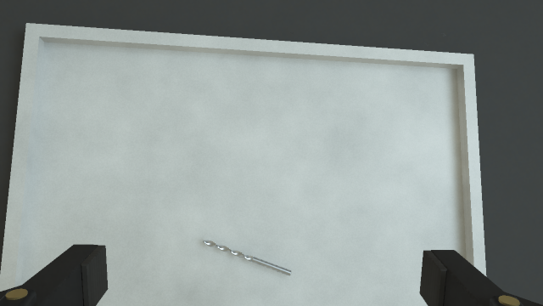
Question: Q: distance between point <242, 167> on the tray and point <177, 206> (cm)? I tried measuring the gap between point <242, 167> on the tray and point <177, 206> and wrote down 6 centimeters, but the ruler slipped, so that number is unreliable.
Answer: Close to 4.5 centimeters.

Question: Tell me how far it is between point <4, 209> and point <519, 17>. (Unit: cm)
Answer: That's roughly 36.1 centimeters.

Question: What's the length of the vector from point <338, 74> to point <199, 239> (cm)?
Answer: Close to 13.6 centimeters.

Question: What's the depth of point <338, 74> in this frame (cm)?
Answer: 29.3 centimeters from the camera.

